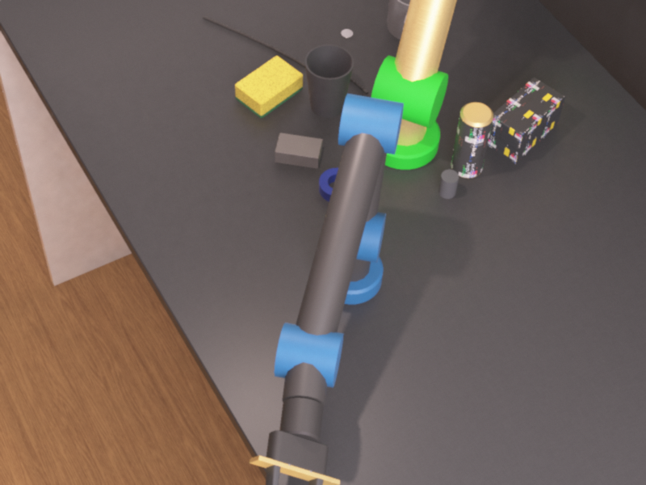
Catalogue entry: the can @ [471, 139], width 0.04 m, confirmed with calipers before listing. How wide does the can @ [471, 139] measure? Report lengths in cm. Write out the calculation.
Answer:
True size: about 4.0 cm (as stated)
No estimate is needed, so the answer is 4.0 cm.
